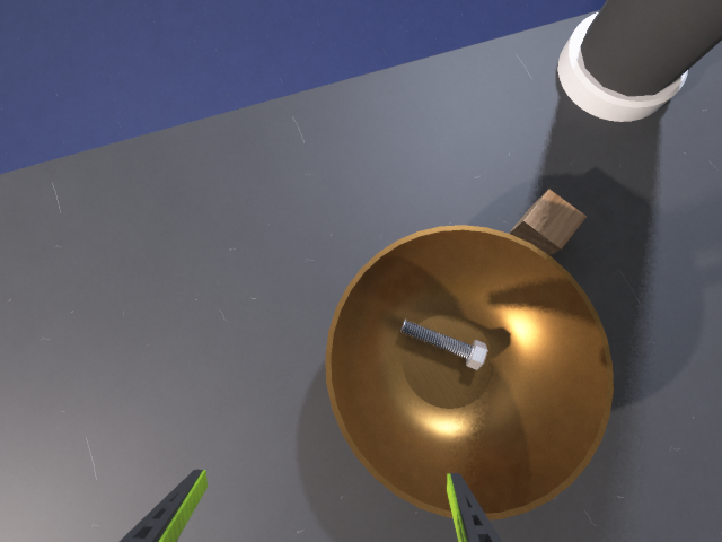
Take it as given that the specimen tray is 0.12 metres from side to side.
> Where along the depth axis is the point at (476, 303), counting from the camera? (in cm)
Approximately 26.1cm.
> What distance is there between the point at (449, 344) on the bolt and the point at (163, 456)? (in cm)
They're about 19.9cm apart.
